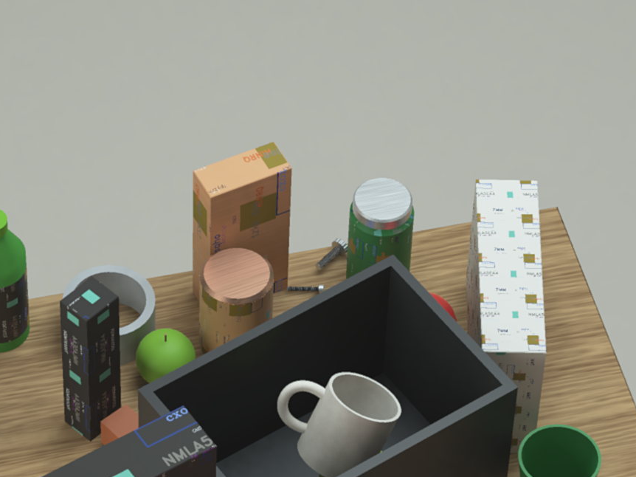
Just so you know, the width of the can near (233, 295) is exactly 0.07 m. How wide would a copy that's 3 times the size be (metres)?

0.21

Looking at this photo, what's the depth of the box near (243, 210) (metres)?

3.38

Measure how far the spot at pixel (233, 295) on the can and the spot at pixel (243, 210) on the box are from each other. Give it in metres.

0.08

